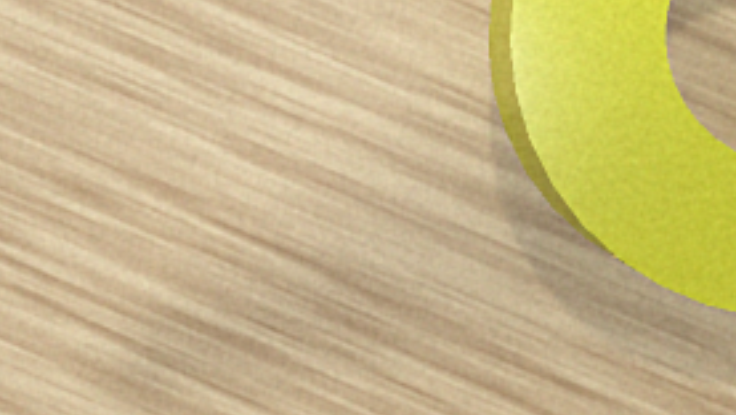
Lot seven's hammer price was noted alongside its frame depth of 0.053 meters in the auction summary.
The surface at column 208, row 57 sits 0.158 meters from the camera.
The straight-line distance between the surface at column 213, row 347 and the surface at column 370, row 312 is 0.022 meters.
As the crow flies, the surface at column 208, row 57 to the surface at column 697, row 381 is 0.08 meters.
